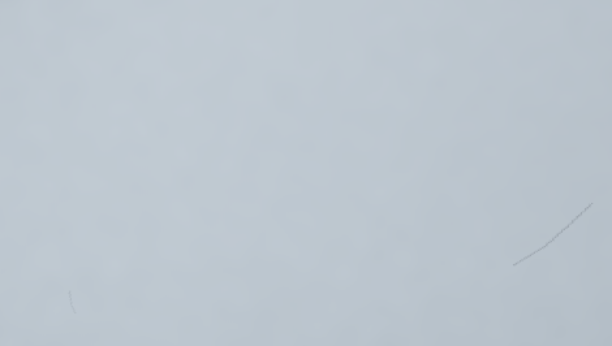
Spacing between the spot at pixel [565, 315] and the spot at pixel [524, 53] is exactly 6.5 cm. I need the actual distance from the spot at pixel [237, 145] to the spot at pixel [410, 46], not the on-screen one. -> The segment joining the spot at pixel [237, 145] and the spot at pixel [410, 46] has a length of 5.1 cm.
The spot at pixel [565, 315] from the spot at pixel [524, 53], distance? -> Straight-line distance, the spot at pixel [565, 315] to the spot at pixel [524, 53]: 6.5 cm.
